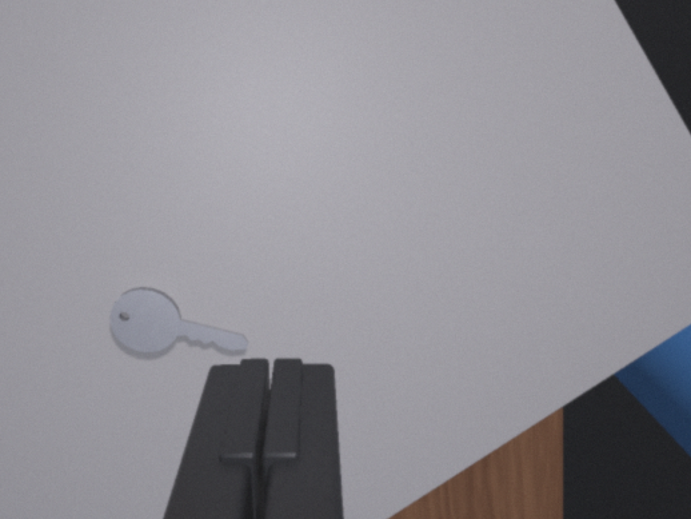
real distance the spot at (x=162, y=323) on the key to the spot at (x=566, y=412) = 114.7 centimetres
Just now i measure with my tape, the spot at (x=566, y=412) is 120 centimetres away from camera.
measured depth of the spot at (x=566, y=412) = 120 centimetres
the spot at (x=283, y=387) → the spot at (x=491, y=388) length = 16.1 centimetres
